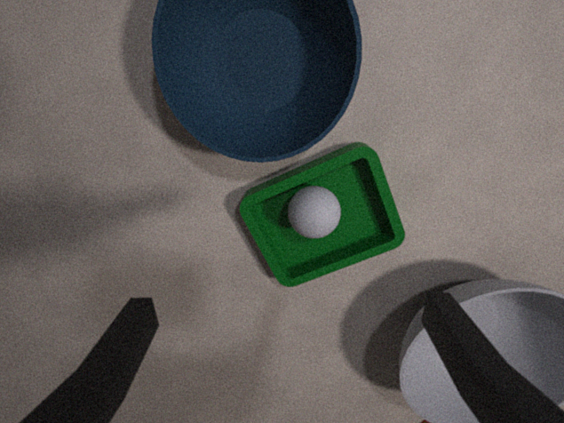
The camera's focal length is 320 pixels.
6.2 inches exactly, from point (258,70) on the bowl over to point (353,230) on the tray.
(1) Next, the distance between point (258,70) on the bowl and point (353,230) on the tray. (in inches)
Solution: 6.2
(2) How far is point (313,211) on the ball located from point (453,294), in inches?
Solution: 5.6
